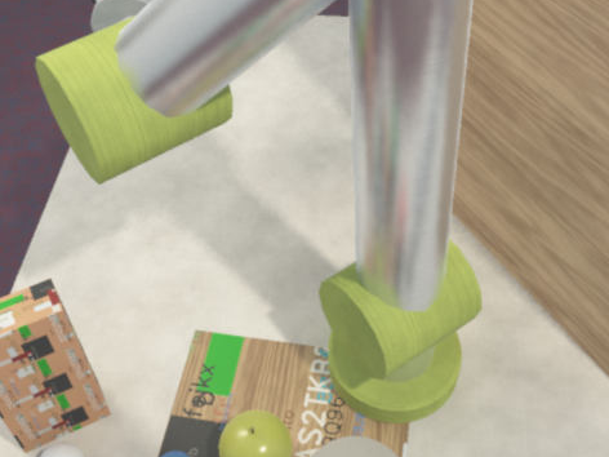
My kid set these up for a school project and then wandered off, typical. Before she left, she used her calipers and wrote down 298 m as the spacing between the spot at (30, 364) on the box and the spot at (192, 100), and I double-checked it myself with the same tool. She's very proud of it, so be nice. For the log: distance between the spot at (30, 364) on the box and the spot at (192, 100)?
298 m can't be right. It looks like about 298 mm.

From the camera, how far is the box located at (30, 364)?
724 mm.

